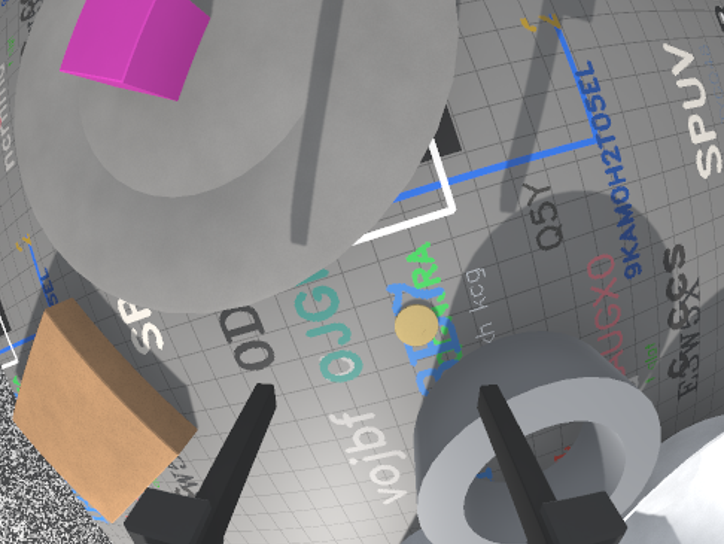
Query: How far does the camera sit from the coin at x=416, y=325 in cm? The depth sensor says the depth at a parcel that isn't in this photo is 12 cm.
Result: 16.7 cm
